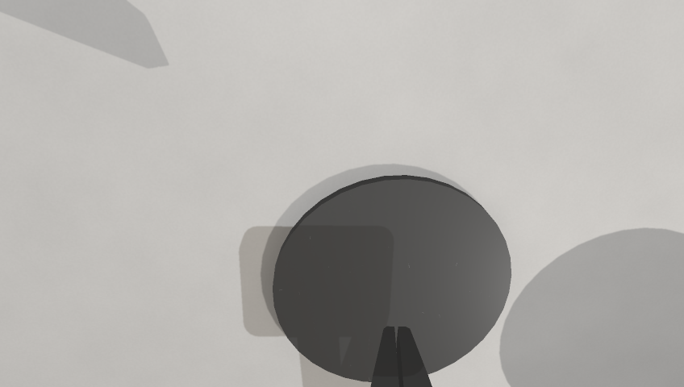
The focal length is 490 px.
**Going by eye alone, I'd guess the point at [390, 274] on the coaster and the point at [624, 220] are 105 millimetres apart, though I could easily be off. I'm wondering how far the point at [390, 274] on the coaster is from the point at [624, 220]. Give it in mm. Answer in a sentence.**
A string stretched from the point at [390, 274] on the coaster to the point at [624, 220] would measure 91 millimetres.

